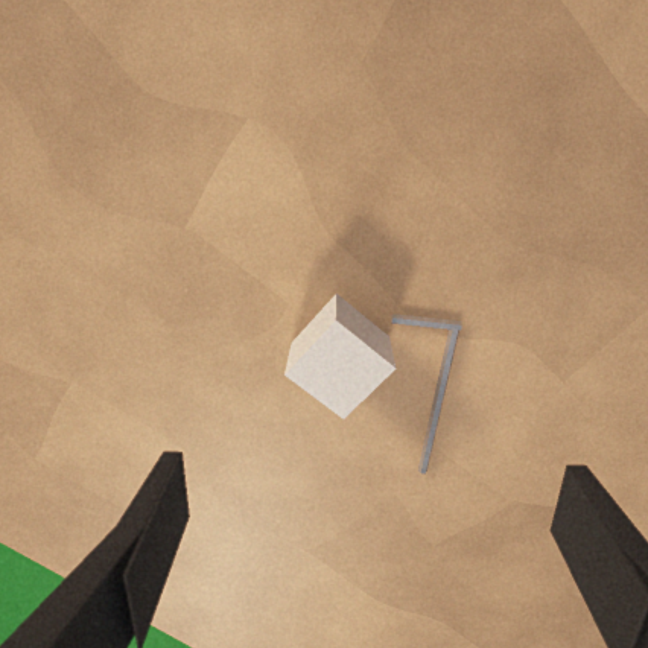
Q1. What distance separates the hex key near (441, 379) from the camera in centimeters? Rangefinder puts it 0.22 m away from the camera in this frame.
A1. 22 cm

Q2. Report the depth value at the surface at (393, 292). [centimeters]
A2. 21 cm

